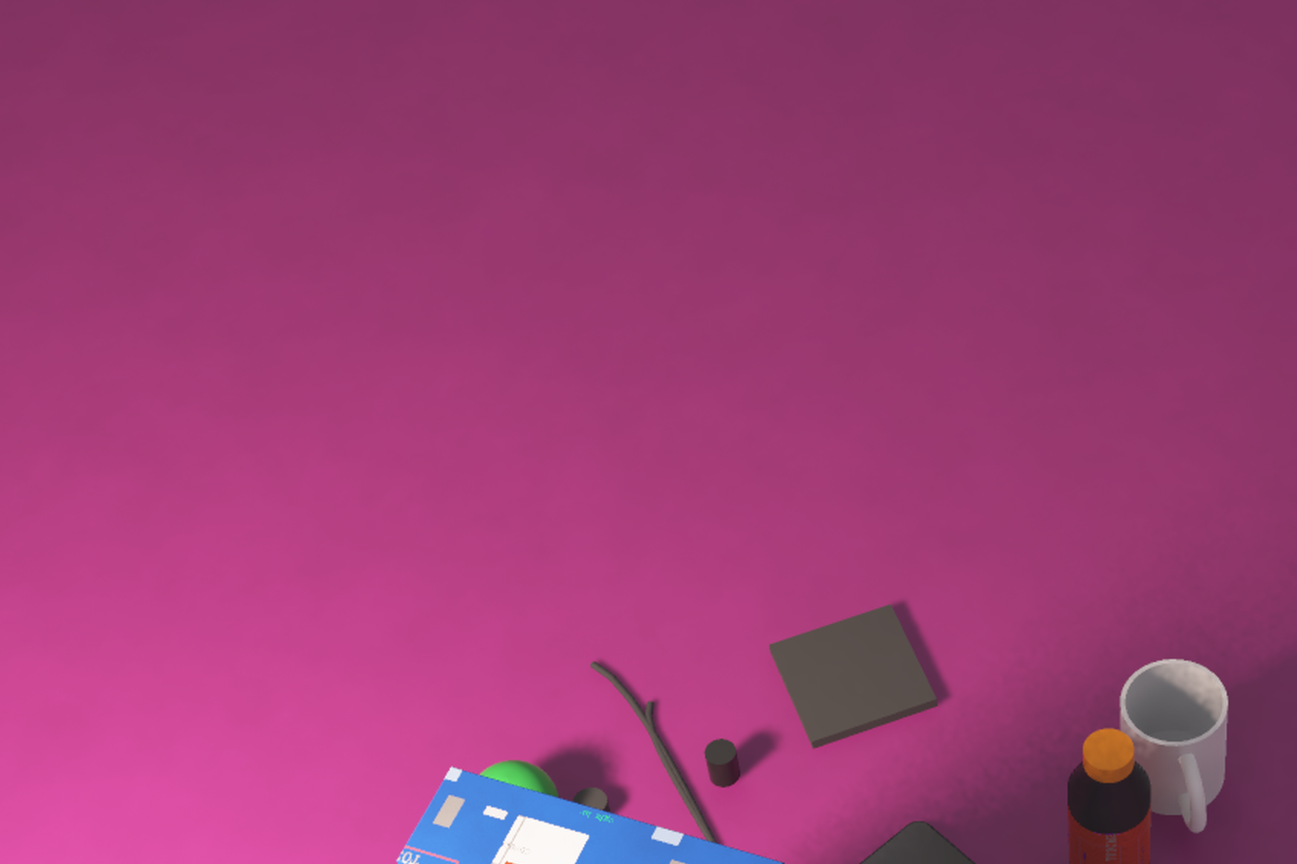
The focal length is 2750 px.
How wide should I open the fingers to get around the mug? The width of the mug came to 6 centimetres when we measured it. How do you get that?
Physical size = 6.0 cm (your figure)
There's nothing to calculate: the width is 6.0 cm.
